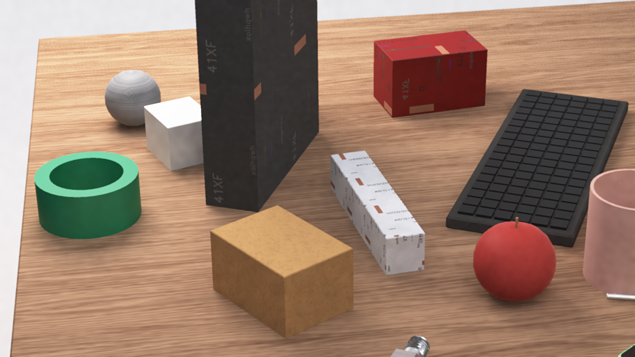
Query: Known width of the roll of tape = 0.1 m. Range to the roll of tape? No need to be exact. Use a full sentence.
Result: The camera sees the roll of tape at a depth of 1.29 m.
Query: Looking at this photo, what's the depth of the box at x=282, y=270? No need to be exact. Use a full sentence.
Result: The depth of the box at x=282, y=270 is 1.12 m.
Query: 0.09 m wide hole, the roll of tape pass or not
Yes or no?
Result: No
